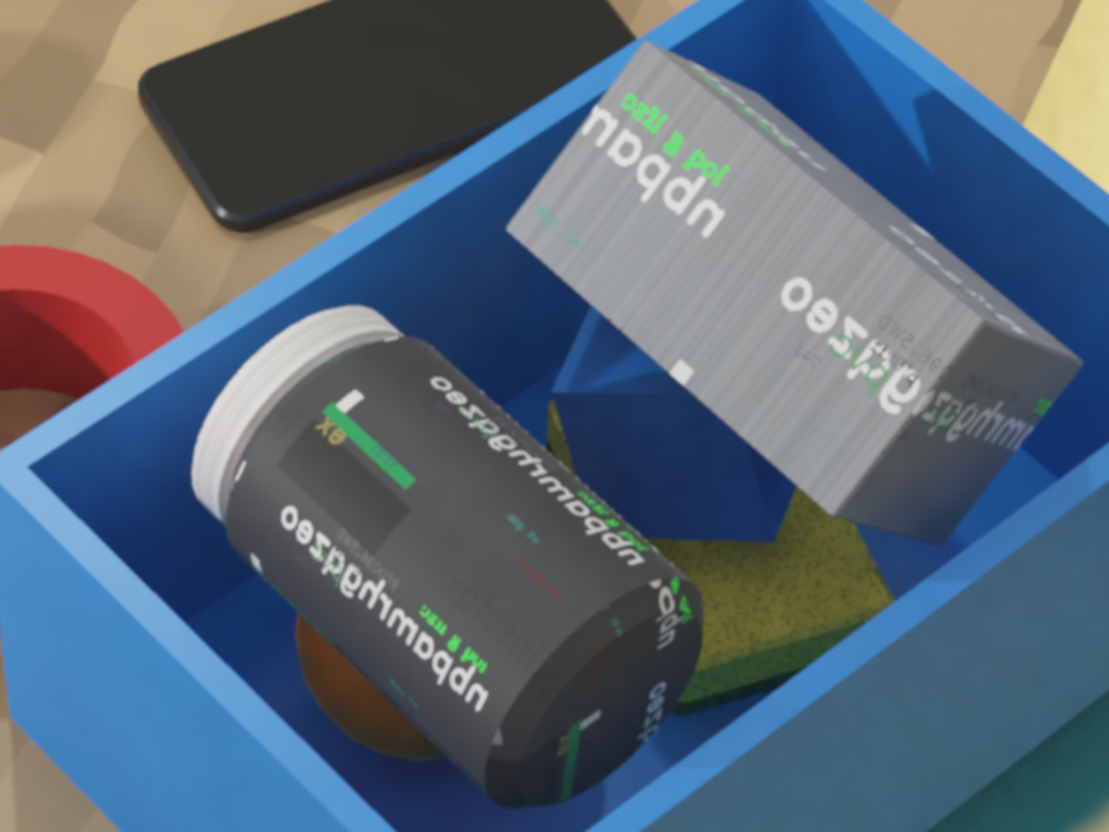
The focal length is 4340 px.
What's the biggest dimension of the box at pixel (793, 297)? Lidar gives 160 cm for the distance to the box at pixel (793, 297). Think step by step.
Distance = 160.0 cm, as given
Endpoints: (581, 128), (999, 472)
Size in pixels = √((999 − 581)² + (472 − 128)²) = 541 px
True size = distance × size in pixels ÷ focal length = 160.0 × 541 ÷ 4340 = 19.9 cm
